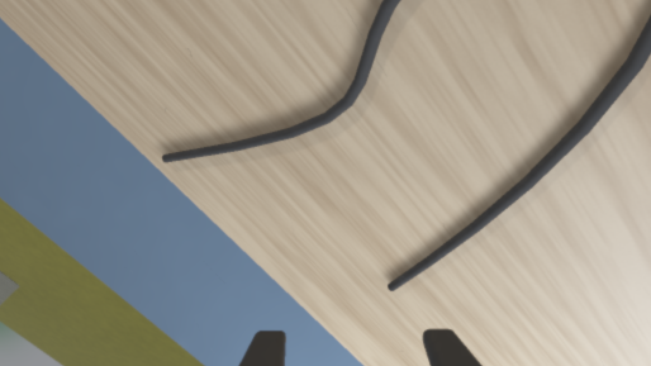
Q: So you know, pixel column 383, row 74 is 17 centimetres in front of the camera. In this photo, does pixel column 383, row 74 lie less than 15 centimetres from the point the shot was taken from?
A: Nope
